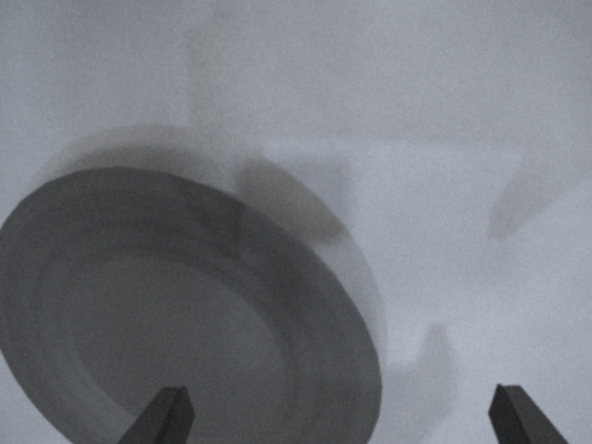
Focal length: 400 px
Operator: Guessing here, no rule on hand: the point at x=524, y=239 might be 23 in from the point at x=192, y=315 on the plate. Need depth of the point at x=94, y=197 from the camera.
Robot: That's 5.6 in.
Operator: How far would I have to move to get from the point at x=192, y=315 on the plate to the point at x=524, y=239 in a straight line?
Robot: That's roughly 5.8 in.
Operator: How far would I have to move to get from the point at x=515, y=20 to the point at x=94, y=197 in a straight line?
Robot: Straight line: 6.7 in.
